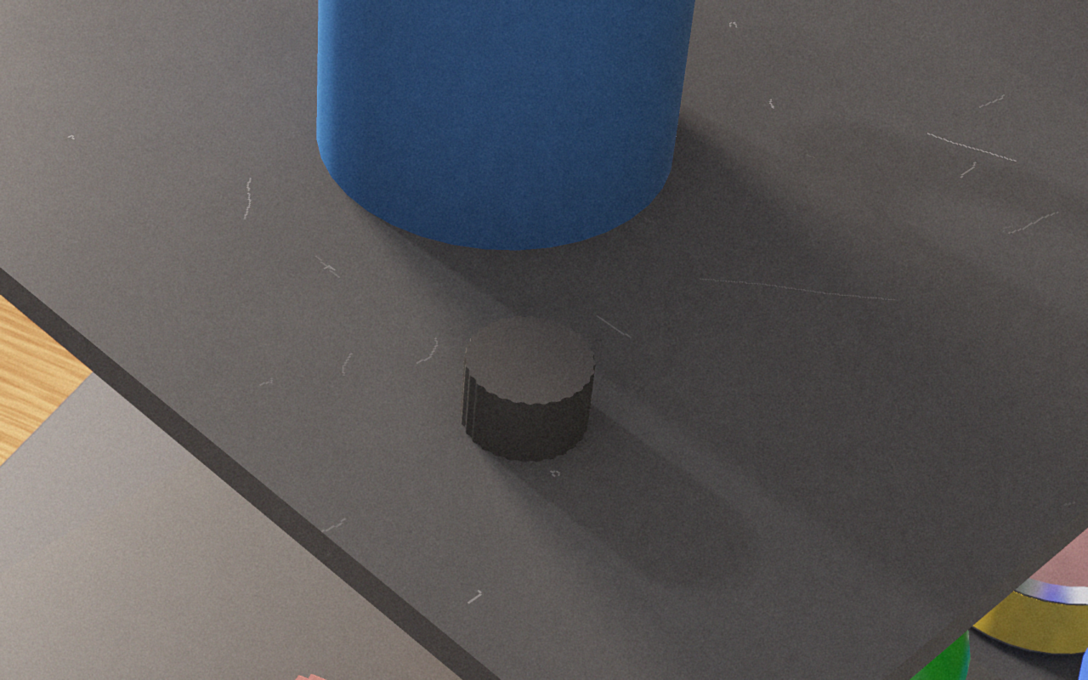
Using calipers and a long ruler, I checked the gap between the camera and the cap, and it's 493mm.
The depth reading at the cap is 493mm.
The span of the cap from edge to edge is 28mm.
